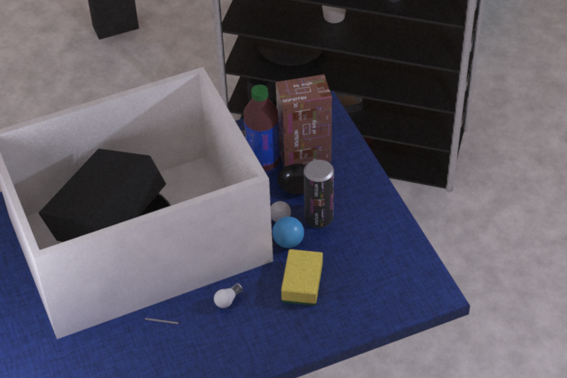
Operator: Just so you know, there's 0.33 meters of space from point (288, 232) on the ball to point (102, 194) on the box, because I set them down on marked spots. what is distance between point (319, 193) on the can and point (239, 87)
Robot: 1.44 meters
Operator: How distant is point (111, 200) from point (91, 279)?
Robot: 0.14 meters
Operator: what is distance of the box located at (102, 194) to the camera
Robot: 2.04 meters
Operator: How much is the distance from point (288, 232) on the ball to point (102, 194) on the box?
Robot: 0.33 meters
